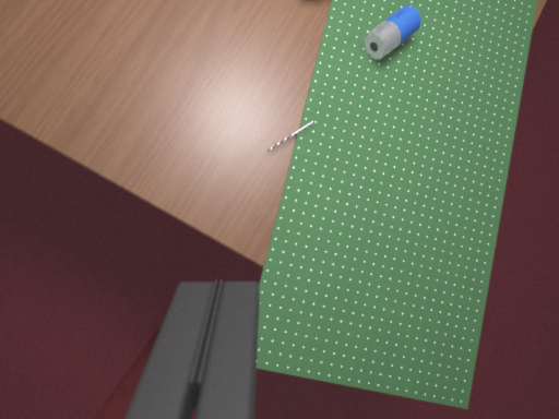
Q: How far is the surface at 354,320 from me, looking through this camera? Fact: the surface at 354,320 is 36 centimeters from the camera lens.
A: 36 centimeters
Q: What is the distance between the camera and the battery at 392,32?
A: approx. 35.9 centimeters
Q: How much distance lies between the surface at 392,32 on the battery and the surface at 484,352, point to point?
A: approx. 135.7 centimeters
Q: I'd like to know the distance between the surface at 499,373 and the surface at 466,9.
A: approx. 138.7 centimeters
